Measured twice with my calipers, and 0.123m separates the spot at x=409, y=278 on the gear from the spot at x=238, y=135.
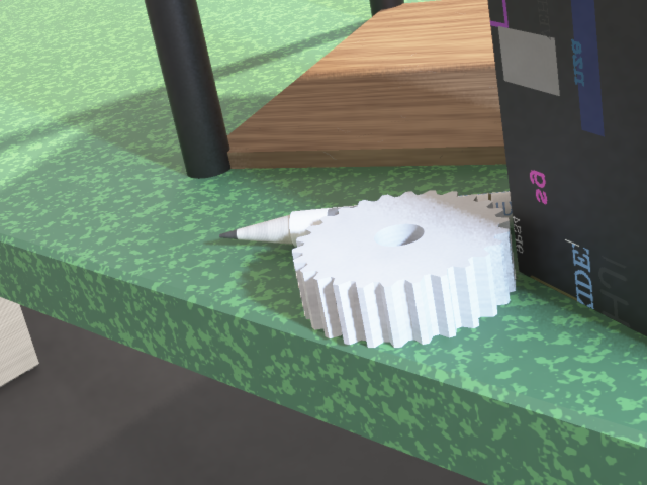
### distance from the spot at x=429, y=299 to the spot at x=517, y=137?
~0.033m

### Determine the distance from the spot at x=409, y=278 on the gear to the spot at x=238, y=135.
0.123m

